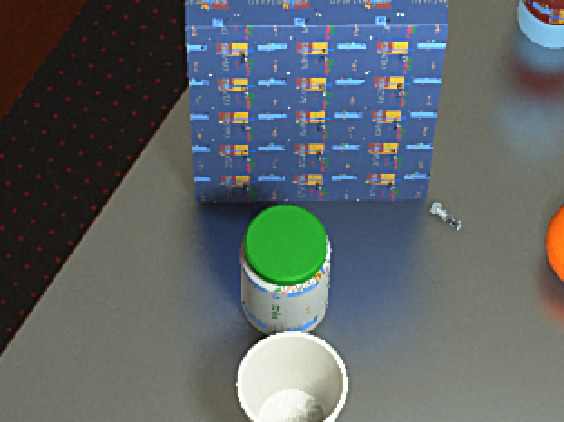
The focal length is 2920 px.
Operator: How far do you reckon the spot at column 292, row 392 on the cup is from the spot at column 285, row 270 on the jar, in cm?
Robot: 13
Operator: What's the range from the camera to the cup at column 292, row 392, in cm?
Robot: 229
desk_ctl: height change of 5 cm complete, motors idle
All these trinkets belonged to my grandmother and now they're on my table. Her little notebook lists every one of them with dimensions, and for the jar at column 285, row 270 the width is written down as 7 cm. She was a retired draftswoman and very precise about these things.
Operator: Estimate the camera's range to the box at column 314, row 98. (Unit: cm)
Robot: 230
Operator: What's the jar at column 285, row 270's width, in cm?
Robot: 7
